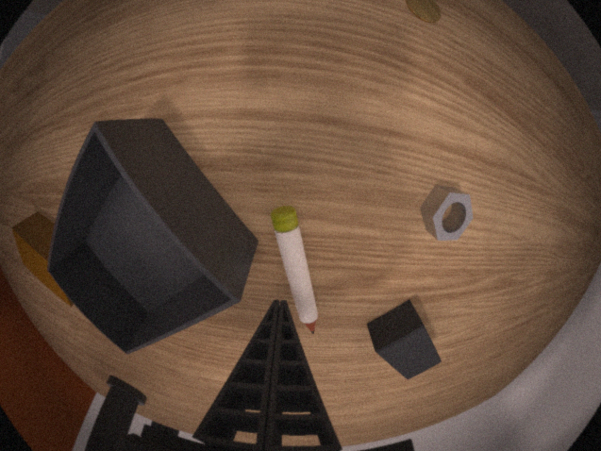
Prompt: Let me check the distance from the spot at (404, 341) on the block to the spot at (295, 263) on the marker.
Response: 0.086 m

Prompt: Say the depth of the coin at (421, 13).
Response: 0.058 m

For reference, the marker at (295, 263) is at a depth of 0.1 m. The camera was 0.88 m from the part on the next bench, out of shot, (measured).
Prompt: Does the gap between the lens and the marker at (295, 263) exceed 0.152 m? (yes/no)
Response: no

